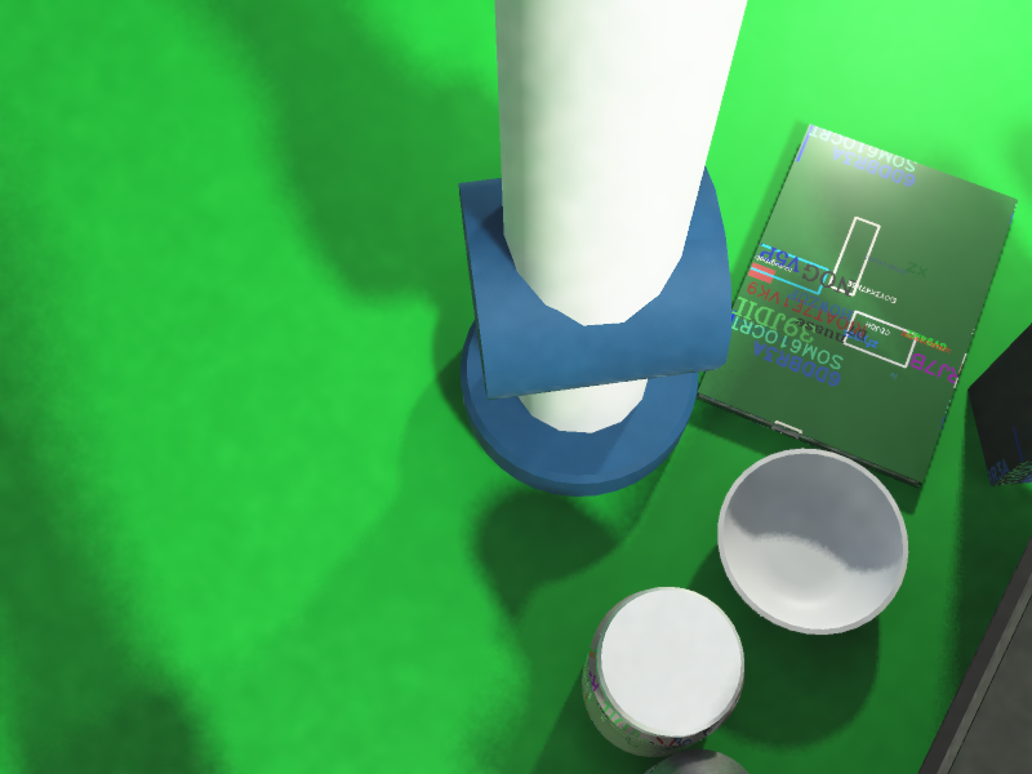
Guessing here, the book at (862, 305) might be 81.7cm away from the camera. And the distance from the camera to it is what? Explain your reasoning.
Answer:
Actual size ≈ 14.1 cm
Endpoints: (754, 258), (969, 344)
Apparent size = √((969 - 754)² + (344 - 258)²) = 232 px
Focal length ≈ 1200 px
Depth = focal length × actual size / apparent size = 1200 × 14.1 / 232 = 72.9 cm
